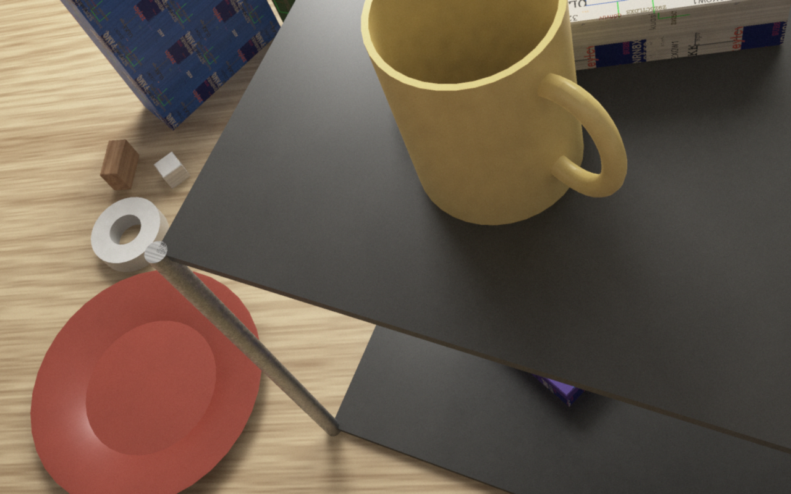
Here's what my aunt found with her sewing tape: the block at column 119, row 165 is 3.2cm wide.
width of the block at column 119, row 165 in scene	3.2cm
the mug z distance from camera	36.1cm
